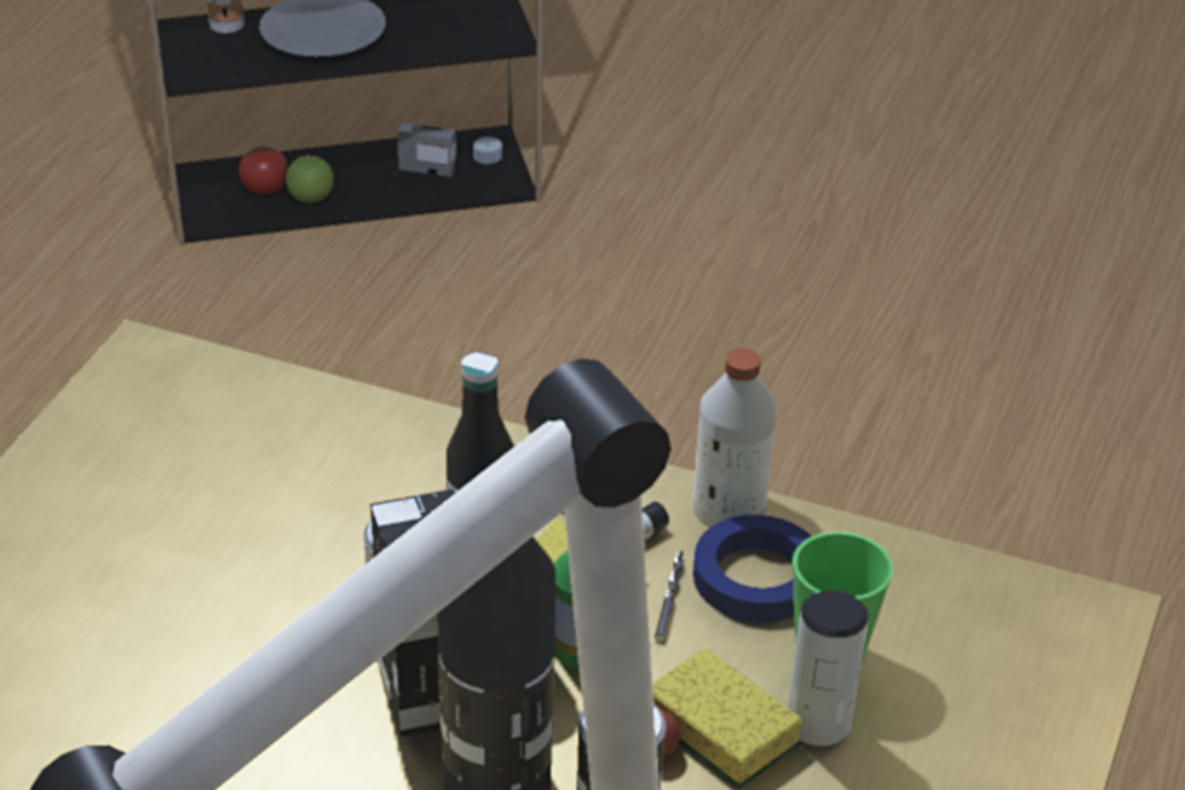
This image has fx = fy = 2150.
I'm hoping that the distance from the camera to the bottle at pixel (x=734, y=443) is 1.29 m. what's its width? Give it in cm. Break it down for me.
Depth ≈ 188.8 cm
Opposite edges: (697, 435), (772, 442)
Span in the image = sqrt((772 - 697)^2 + (442 - 435)^2) = 75 px
Actual span = depth * span in the image / focal length = 188.8 * 75 / 2150 = 6.6 cm
